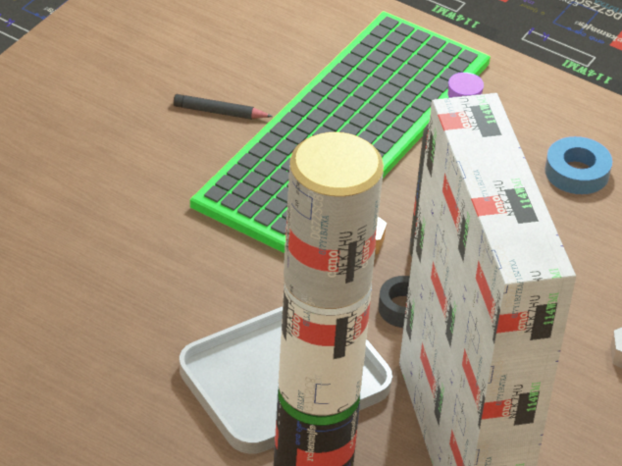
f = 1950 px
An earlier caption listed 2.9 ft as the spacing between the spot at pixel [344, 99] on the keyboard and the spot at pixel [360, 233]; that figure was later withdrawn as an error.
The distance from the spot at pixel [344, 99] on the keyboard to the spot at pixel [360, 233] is 2 ft.
